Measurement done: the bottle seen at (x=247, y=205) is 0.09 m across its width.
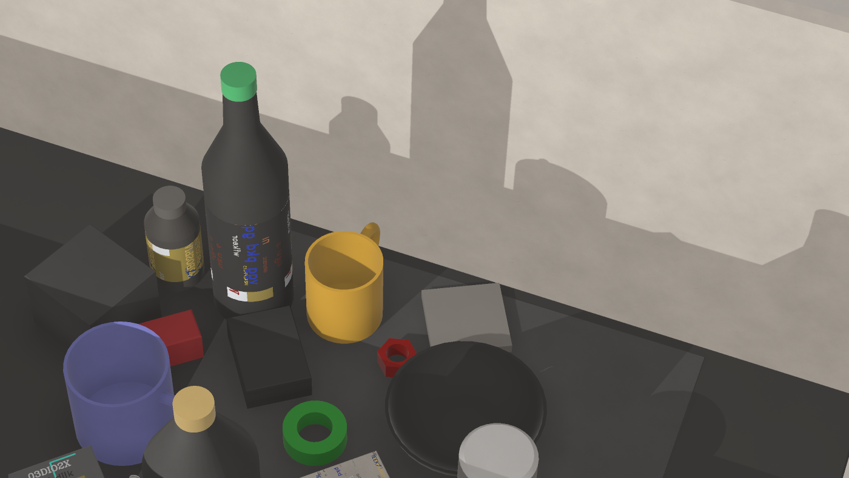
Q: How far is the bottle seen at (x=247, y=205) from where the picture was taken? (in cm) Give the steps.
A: Actual size = 9.0 cm (given)
Edges: (204, 192), (288, 185)
Size in pixels = sqrt((288 - 204)^2 + (192 - 185)^2) = 84 px
Focal length ≈ 1970 px
Depth = focal length * actual size / size in pixels = 1970 * 9.0 / 84 = 211.1 cm
